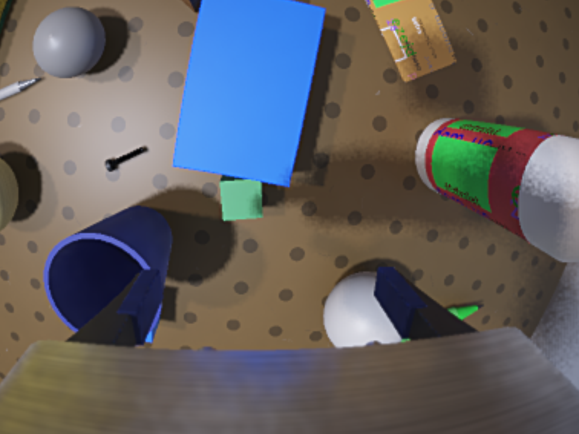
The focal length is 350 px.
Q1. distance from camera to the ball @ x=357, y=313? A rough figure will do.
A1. About 22 cm

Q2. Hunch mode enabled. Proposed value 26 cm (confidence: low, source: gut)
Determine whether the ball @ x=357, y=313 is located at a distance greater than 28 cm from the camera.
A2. No

